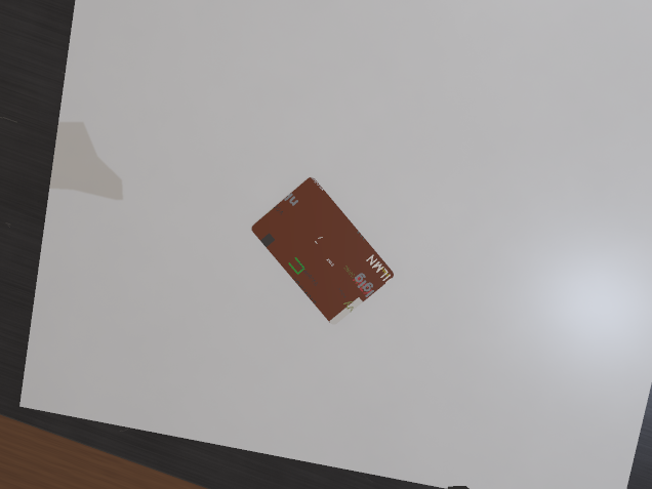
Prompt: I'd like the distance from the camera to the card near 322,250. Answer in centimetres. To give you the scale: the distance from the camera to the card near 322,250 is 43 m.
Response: It looks closer to 42.6 cm, so I'd double-check that 43 m.

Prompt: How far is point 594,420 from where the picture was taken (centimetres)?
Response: around 43 cm

